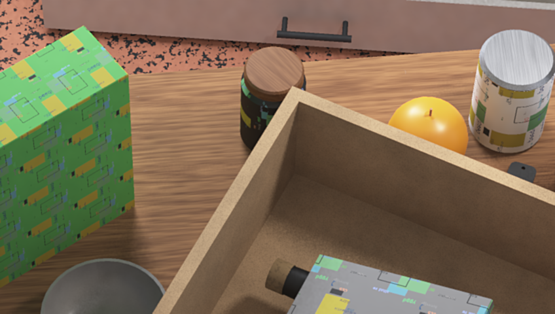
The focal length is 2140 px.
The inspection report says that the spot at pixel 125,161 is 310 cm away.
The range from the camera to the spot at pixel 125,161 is 310 cm.
